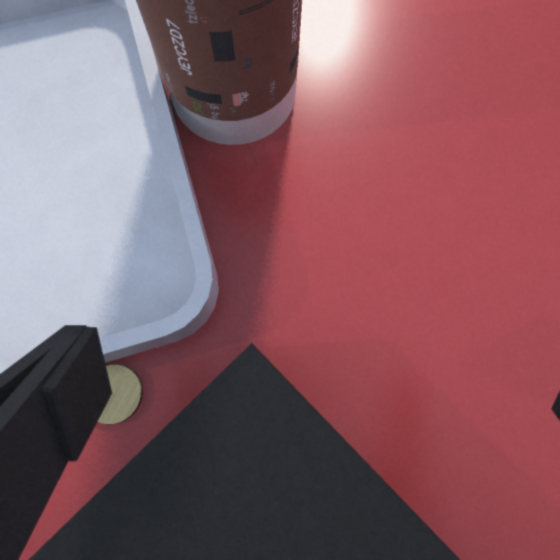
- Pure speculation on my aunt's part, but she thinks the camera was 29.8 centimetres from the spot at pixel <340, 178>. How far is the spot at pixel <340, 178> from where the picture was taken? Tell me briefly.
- That's 16.1 centimetres.
